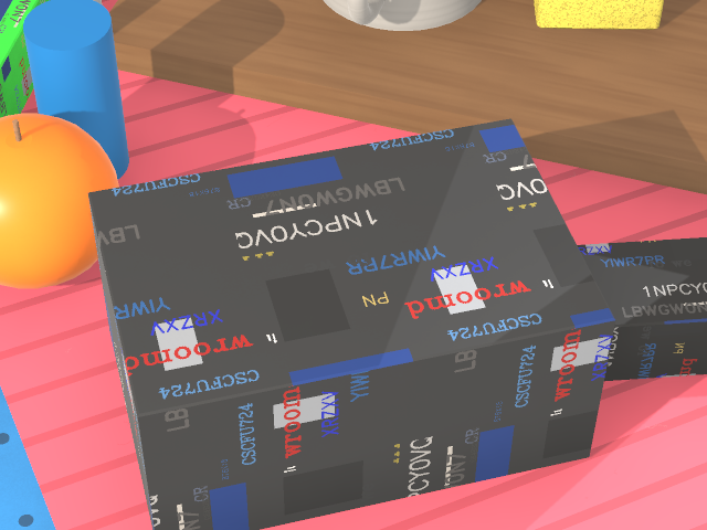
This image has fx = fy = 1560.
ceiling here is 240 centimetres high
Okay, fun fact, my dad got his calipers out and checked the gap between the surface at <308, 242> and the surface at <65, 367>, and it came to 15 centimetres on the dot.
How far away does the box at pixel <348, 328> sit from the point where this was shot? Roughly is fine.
The depth is 63 centimetres.

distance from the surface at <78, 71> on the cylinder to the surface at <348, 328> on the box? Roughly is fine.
It comes to 22 centimetres.

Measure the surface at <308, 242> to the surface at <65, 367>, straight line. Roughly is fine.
That's given as 15 centimetres.

